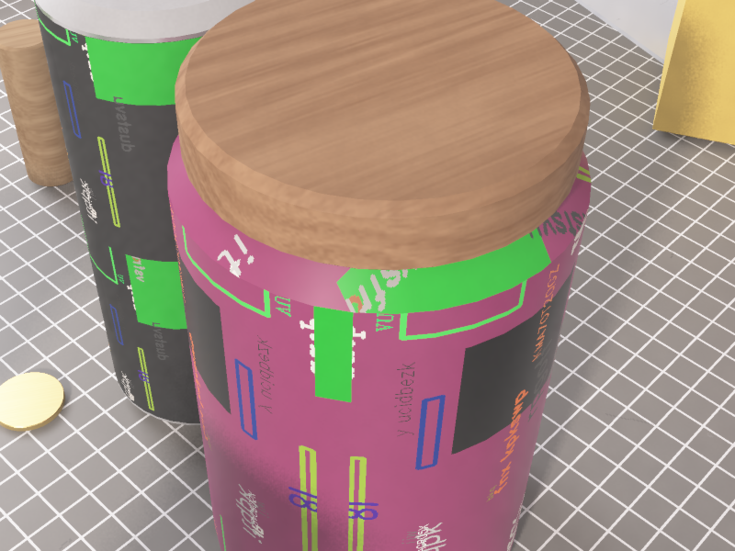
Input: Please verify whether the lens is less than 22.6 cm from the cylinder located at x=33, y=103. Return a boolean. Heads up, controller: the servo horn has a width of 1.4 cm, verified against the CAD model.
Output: false
